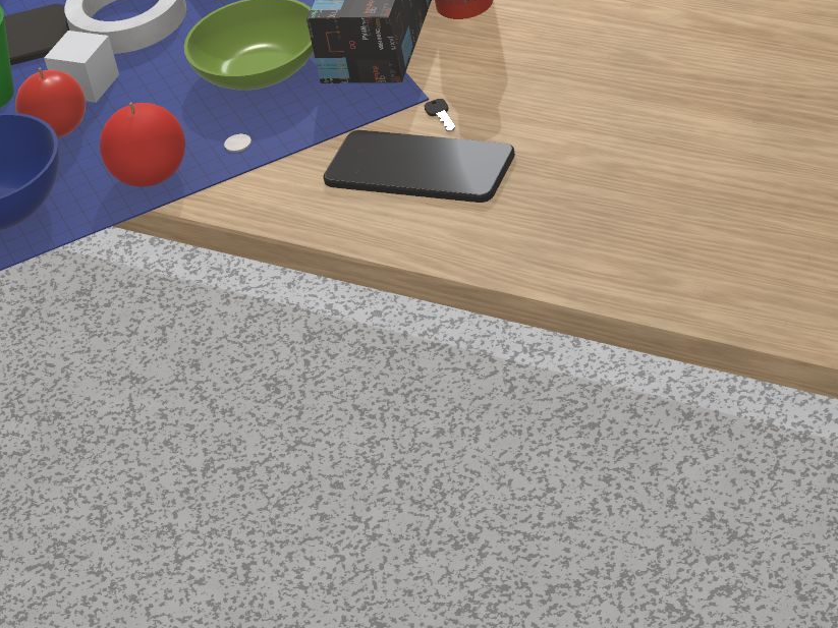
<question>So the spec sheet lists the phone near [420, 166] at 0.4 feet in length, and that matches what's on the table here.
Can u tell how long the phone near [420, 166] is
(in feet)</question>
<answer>0.4 feet</answer>
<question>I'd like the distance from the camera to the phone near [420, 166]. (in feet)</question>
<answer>5.5 feet</answer>
